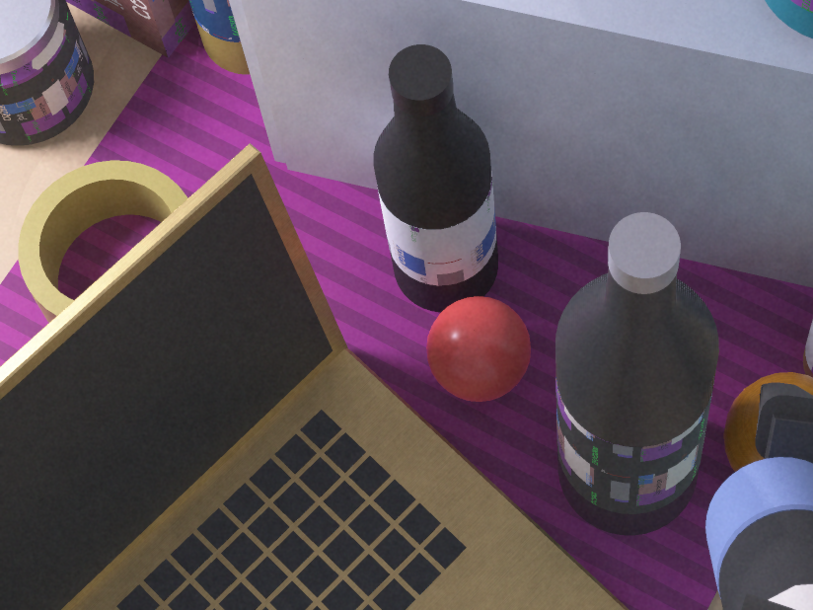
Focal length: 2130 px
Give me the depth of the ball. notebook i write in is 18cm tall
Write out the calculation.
Physical span ≈ 5.5 cm
Edges: (441, 385), (515, 312)
Span in pixels = √((515 - 441)² + (385 - 312)²) = 104 px
Distance from the camera = focal length × physical span / span in pixels = 2130 × 5.5 / 104 = 112.6 cm
